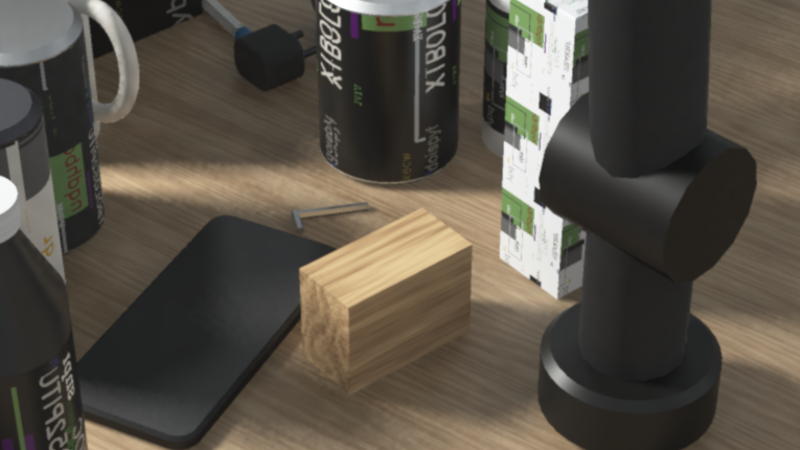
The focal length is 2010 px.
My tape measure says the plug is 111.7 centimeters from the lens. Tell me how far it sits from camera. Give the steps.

Distance from the camera ~ 111.7 cm (from the question)
Answer: 111.7 cm
